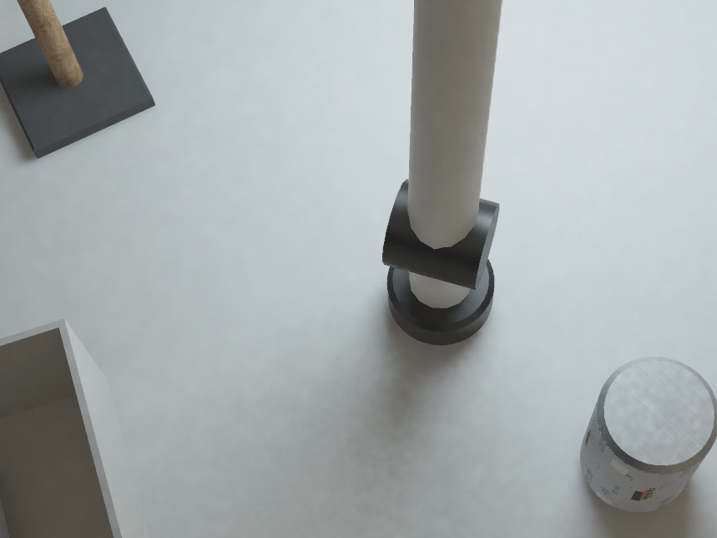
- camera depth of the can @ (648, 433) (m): 0.822
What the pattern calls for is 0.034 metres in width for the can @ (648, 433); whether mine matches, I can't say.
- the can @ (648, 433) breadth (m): 0.071
